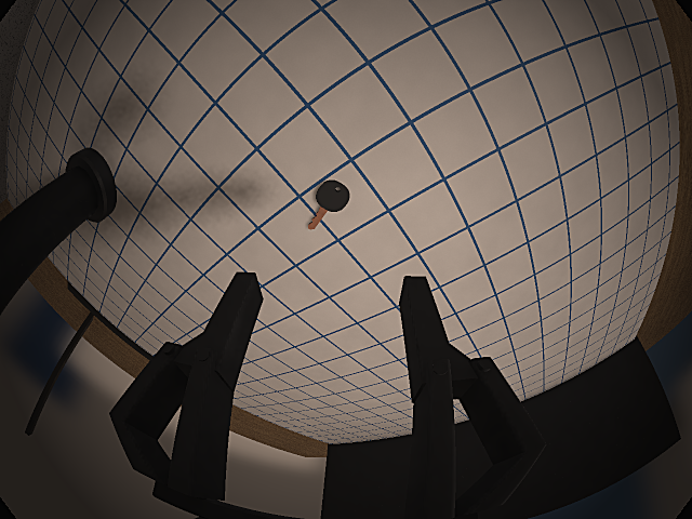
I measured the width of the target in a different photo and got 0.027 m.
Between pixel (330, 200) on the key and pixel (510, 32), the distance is 0.198 m.
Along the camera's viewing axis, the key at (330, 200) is 0.204 m out.
